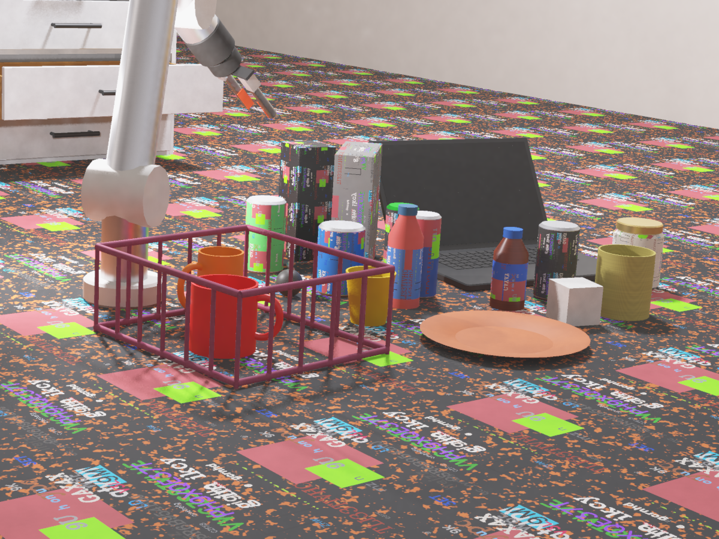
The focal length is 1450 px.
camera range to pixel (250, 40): 6.72 meters.
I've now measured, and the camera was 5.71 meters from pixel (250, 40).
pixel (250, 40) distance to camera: 5.71 meters.
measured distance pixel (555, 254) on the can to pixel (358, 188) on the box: 0.29 meters.
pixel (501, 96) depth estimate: 4.5 meters.
